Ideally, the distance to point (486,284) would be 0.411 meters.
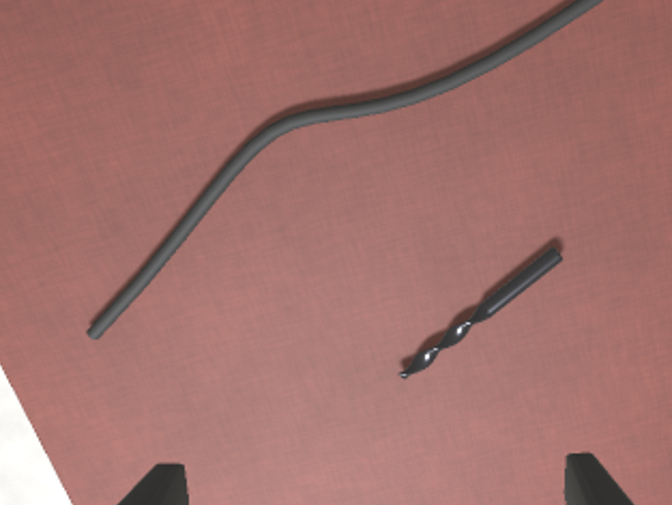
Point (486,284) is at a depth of 0.308 meters.
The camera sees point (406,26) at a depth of 0.274 meters.
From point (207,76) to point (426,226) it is 0.111 meters.
